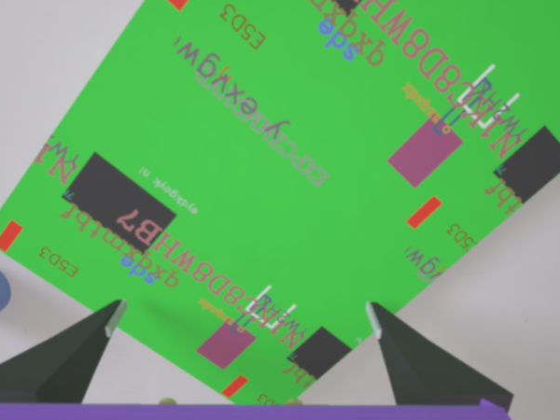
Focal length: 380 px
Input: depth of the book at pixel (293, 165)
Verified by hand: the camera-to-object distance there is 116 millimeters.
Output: 116 millimeters
